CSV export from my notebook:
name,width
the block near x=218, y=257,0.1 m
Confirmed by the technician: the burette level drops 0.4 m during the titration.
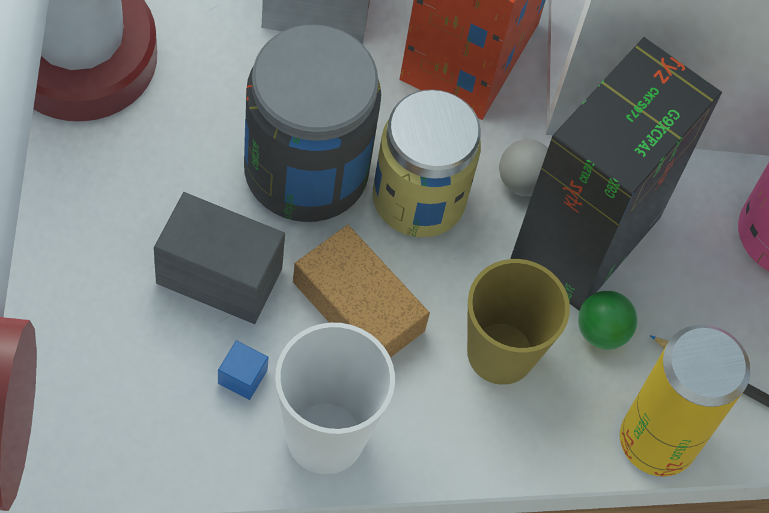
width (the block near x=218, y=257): 0.1 m
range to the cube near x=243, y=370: 1.329 m
